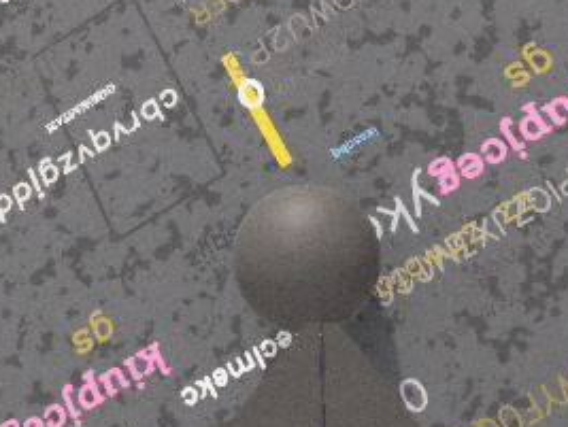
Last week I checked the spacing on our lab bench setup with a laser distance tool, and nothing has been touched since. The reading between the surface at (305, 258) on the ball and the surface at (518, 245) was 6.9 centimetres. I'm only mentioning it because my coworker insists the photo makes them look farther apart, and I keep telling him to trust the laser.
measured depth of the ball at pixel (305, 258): 21.1 centimetres
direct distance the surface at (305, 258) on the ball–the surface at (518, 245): 6.9 centimetres
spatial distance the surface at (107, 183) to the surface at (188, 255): 4 centimetres
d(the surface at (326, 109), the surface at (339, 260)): 6.6 centimetres
